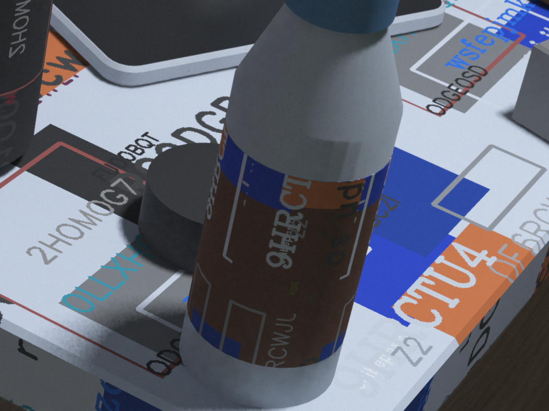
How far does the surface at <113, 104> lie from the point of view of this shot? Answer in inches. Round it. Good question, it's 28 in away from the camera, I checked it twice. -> 28 in.
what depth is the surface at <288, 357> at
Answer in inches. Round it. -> About 23 in.
